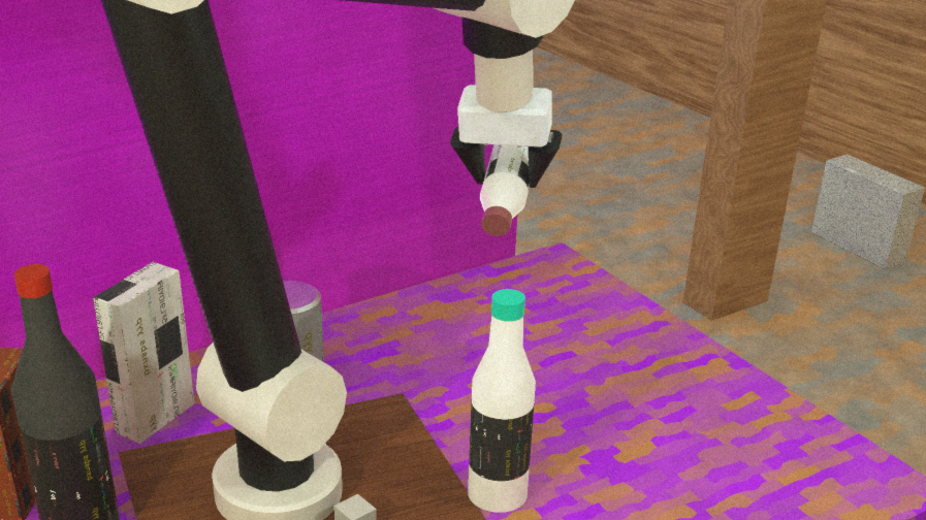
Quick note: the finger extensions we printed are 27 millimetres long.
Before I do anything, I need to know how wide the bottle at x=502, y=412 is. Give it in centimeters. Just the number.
5.7

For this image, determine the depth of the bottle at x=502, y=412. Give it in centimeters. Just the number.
113.1

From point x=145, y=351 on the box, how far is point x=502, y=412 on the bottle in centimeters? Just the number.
39.3

